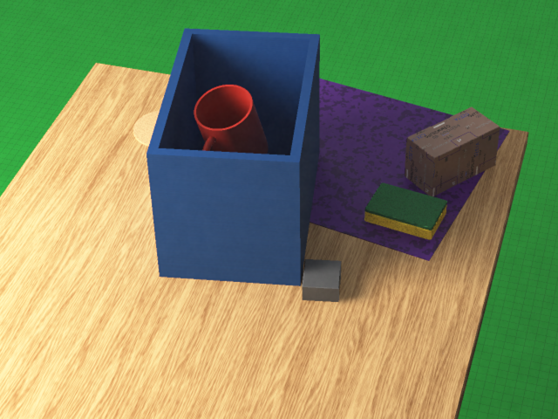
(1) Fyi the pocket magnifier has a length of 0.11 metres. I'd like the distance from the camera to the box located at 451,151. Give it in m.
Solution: 1.9 metres
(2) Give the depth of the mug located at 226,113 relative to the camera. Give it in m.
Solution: 1.83 metres
